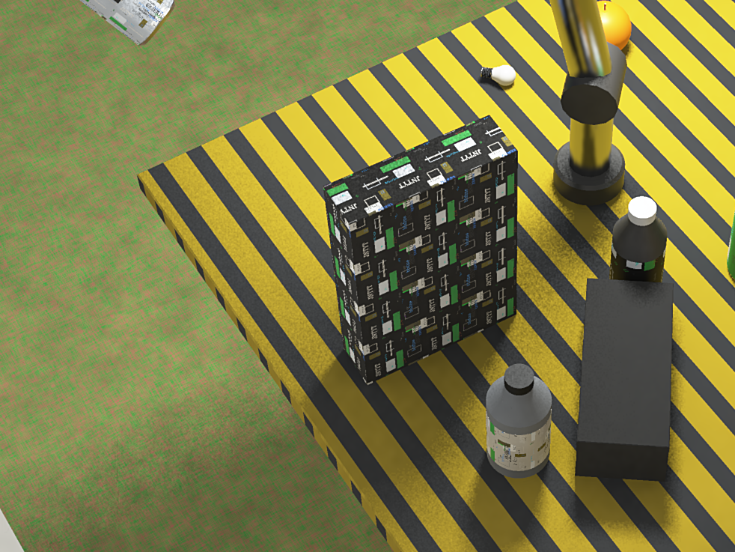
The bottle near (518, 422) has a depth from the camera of 1.8 m.
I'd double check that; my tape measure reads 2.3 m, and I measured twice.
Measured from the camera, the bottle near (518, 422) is 2.3 m away.
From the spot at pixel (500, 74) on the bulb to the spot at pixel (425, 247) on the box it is 0.6 m.
